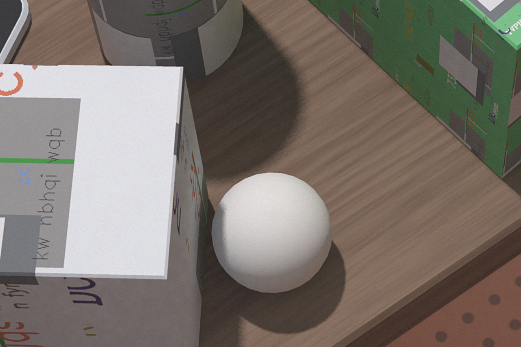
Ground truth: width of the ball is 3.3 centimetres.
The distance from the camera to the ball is 52.9 centimetres.
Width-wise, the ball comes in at 3.3 centimetres.
